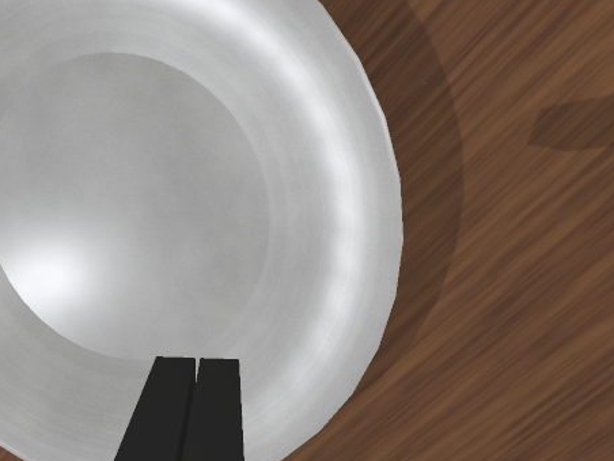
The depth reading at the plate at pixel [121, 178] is 18.9 cm.
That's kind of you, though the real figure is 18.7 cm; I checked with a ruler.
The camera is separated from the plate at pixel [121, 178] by 18.7 cm.
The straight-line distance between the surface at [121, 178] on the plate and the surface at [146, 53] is 4.8 cm.
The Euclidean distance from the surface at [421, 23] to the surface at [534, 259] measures 8.8 cm.
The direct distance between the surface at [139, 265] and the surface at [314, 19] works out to 11.5 cm.
